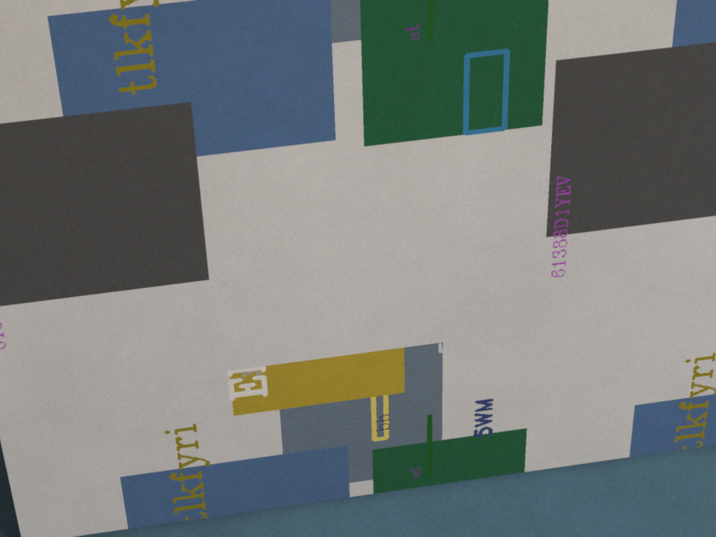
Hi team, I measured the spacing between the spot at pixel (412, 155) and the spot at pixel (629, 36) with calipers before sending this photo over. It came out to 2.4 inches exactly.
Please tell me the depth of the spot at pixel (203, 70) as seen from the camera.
about 16.3 inches
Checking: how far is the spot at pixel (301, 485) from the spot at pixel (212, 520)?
about 1.1 inches
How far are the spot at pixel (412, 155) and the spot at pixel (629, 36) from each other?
2.4 inches
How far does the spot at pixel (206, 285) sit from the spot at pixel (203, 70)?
about 2.6 inches
